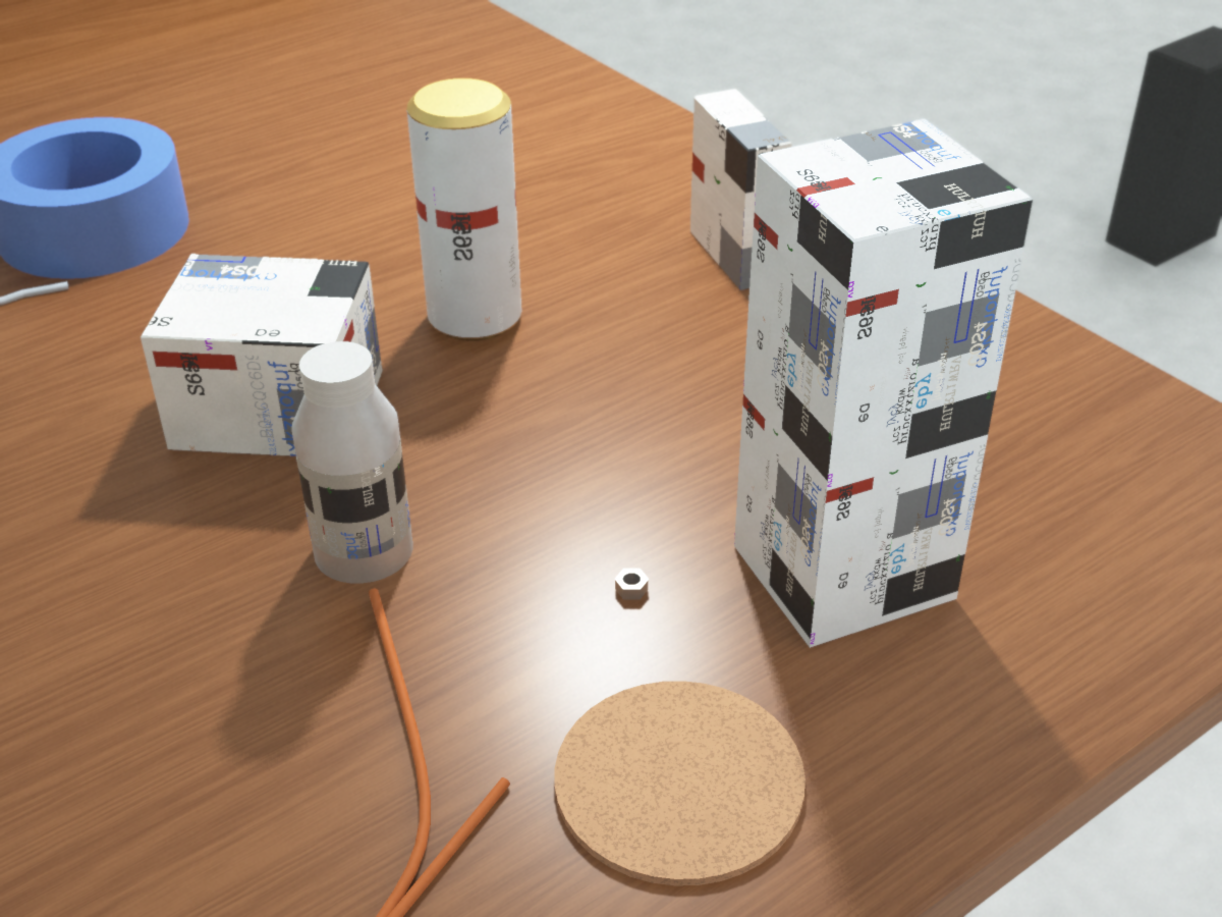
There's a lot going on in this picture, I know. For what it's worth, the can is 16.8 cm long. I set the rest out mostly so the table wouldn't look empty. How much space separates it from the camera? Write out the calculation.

Actual size = 16.8 cm (from the question)
Opposite edges: (457, 78), (472, 340)
Apparent size = √((472 − 457)² + (340 − 78)²) = 262 px
Focal length ≈ 1480 px
Depth = focal length × actual size ÷ apparent size = 1480 × 16.8 ÷ 262 = 94.9 cm
